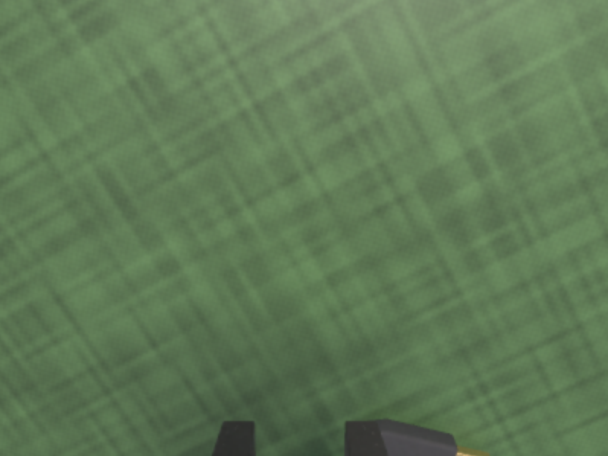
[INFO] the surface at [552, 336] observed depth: 7.6 inches
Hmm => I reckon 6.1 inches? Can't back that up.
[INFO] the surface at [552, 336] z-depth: 7.6 inches
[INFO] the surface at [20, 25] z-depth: 6.8 inches
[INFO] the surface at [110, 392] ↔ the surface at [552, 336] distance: 5.4 inches
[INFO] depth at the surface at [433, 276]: 7.4 inches
